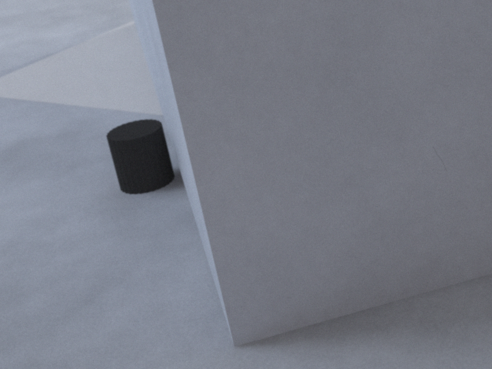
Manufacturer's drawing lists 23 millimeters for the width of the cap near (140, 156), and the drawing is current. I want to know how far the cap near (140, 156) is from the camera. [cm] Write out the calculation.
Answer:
Physical span ≈ 2.3 cm (as stated)
Opposite edges: (113, 163), (167, 150)
Apparent span = sqrt((167 - 113)^2 + (163 - 150)^2) = 56 px
Focal length ≈ 1080 px
Distance = focal length * physical span / apparent span = 1080 * 2.3 / 56 = 44.4 cm
